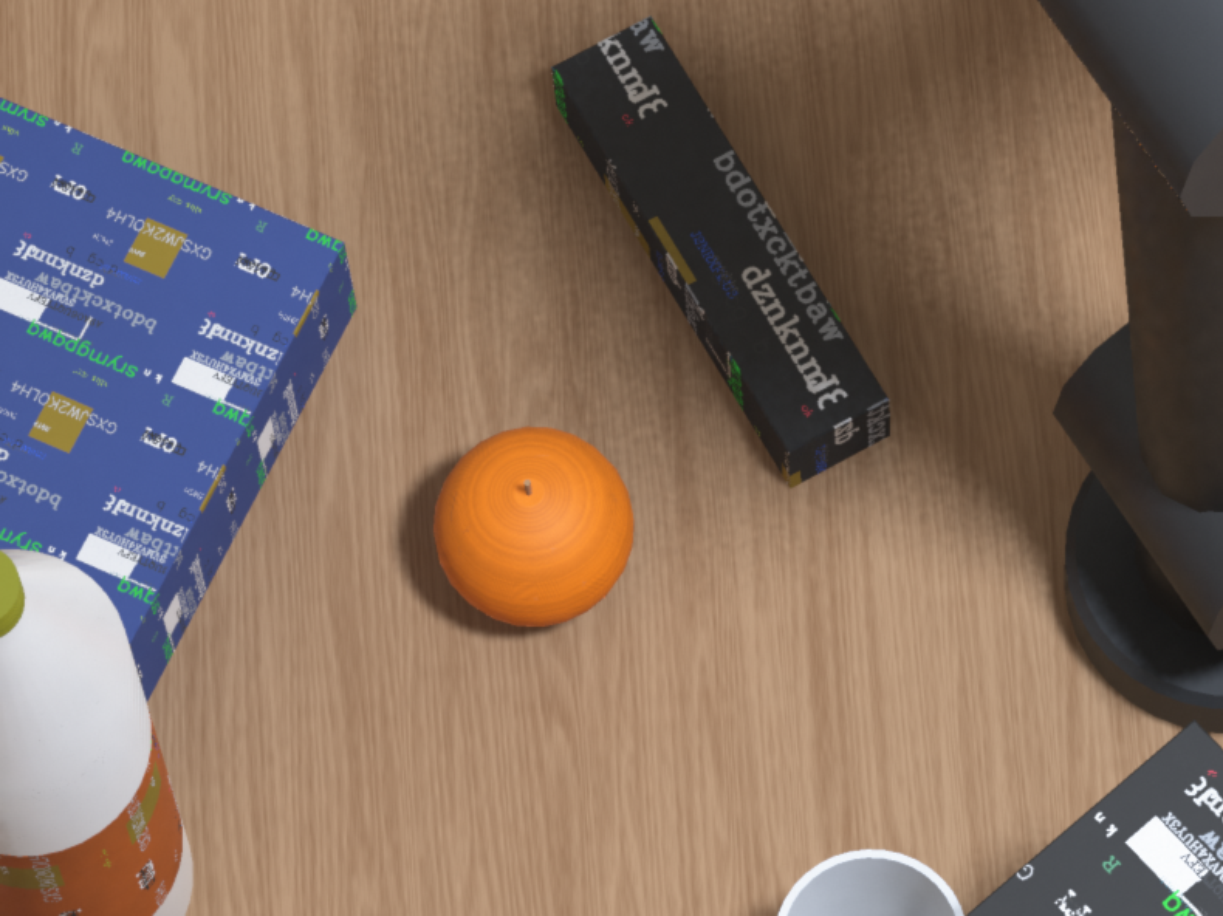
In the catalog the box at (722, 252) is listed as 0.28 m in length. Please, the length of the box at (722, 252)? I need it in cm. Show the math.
Physical size = 28.0 cm (given)
No estimate is needed, so the answer is 28.0 cm.
